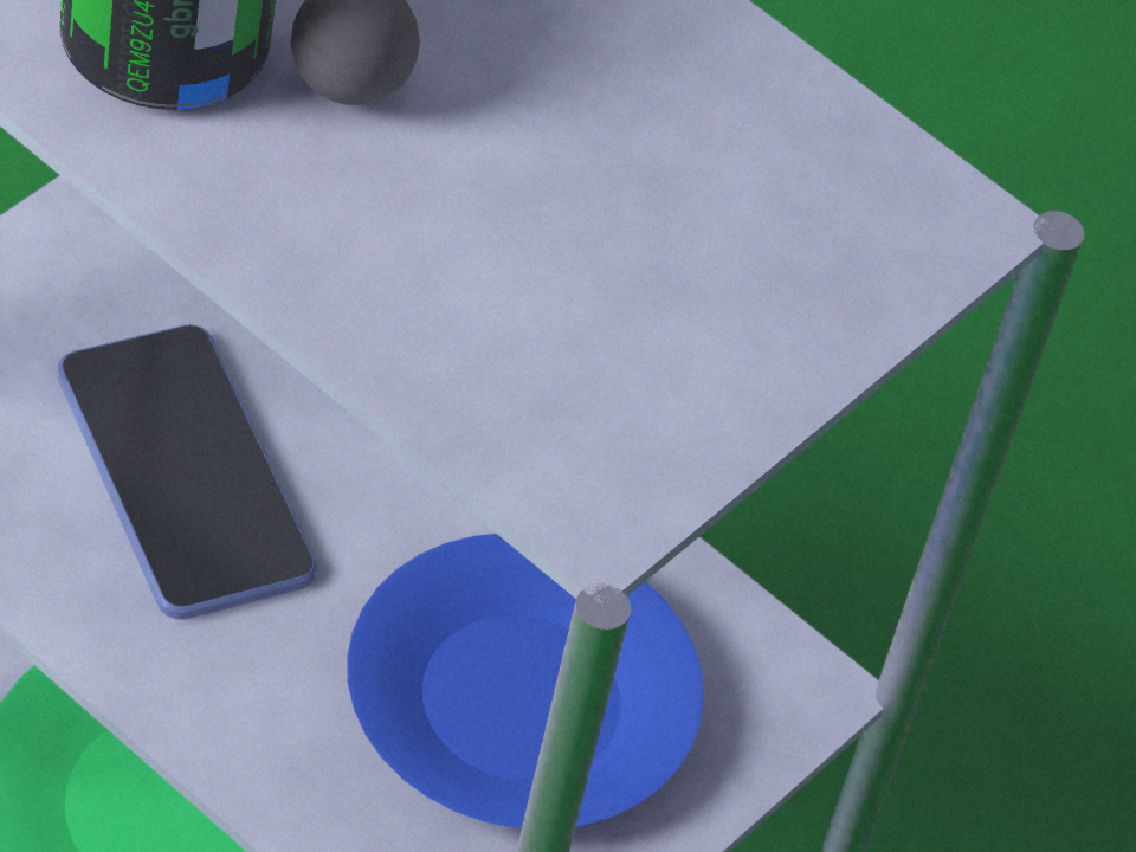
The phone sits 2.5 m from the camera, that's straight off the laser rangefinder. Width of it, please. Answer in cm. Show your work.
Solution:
Distance from the camera ~ 250.0 cm (given)
Edge pixels: (113, 502), (258, 438)
Span in pixels = sqrt((258 - 113)**2 + (502 - 438)**2) = 158 px
Focal length ~ 4280 px
Real span = distance from the camera * span in pixels / focal length = 250.0 * 158 / 4280 = 9.2 cm
